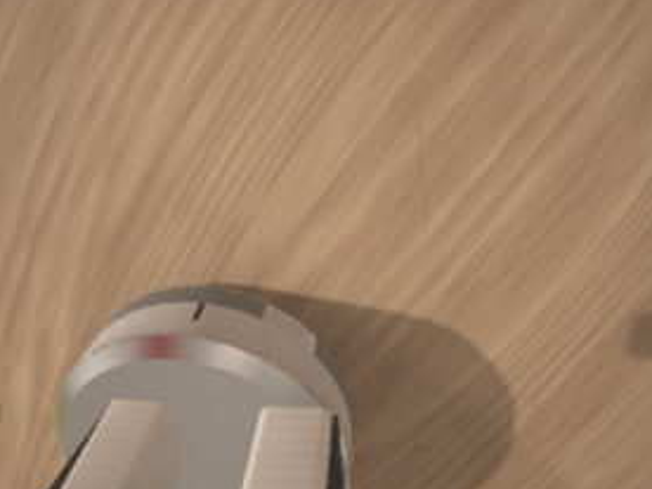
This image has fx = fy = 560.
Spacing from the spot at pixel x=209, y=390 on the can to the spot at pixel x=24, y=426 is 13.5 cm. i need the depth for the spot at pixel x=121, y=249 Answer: About 19.4 cm
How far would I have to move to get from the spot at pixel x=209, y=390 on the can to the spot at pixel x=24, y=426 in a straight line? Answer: 13.5 cm
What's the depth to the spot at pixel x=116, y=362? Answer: About 16 cm
